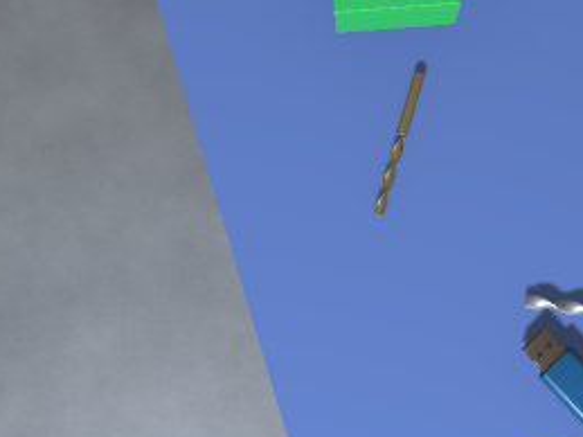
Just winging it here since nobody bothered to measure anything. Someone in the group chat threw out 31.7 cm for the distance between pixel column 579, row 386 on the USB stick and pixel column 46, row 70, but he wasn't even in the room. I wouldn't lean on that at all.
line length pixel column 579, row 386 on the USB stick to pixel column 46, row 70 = 24.2 cm
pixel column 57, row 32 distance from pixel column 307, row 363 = 16.4 cm
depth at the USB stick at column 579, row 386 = 39 cm
